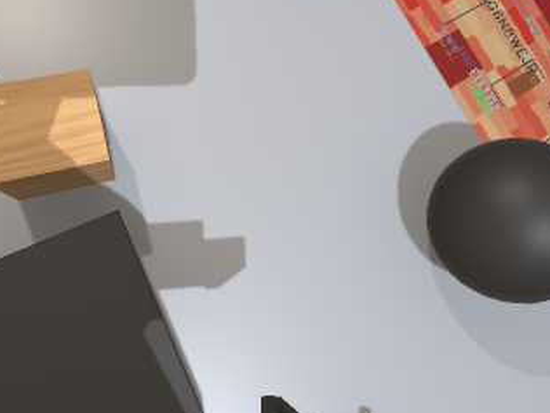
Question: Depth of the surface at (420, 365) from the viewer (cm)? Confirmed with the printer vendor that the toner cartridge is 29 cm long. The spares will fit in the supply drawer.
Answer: Estimated at 23.3 cm.

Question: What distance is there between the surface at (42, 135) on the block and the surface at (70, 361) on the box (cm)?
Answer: I get 7.8 cm.

